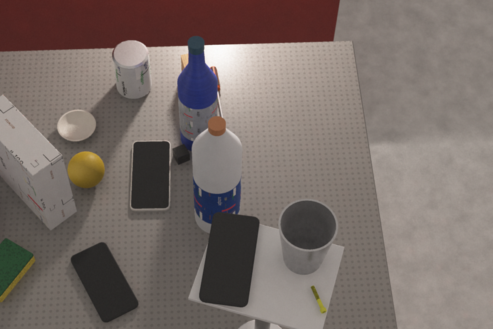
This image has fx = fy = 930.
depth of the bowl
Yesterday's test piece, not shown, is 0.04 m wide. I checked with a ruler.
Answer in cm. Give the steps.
Physical span: about 7.7 cm
Edges: (57, 125), (95, 125)
Span in pixels = 95 - 57 = 38 px
Depth = focal length * physical span / span in pixels = 930 * 7.7 / 38 = 188.4 cm
